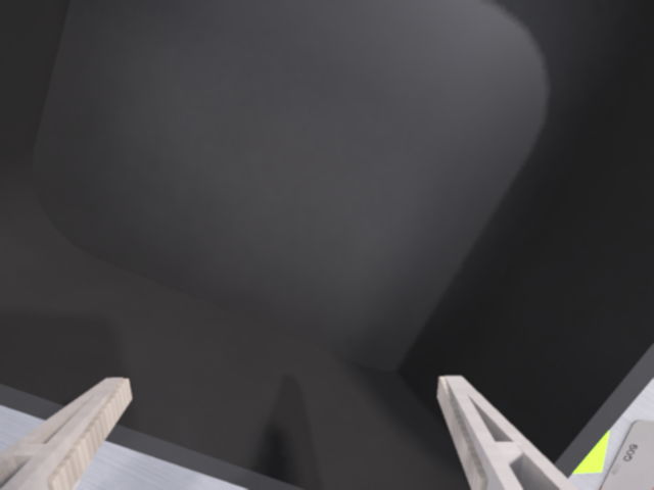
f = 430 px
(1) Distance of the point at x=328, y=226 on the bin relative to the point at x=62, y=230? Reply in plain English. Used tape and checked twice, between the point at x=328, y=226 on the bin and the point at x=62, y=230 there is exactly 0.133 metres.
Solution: According to the information above, 0.133 metres.
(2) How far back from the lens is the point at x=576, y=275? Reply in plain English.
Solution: It's 0.177 metres away.
